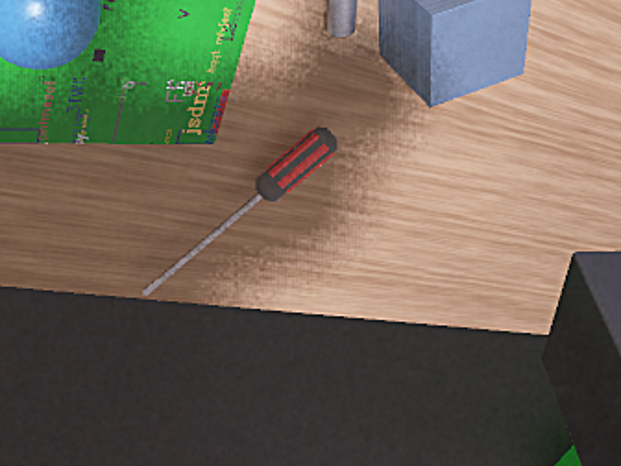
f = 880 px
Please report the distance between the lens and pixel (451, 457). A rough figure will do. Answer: 243 cm
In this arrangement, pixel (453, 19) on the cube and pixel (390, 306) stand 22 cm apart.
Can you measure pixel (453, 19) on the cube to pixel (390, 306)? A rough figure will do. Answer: 22 cm
